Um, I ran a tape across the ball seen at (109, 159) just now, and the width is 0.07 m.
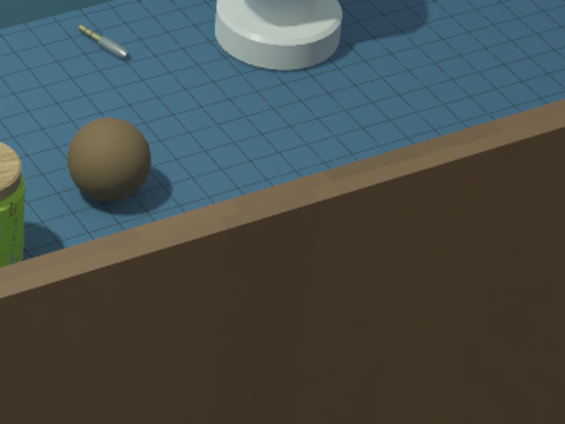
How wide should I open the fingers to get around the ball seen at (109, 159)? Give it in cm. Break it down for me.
Actual span = 7.0 cm (given)
There's nothing to calculate: the width is 7.0 cm.
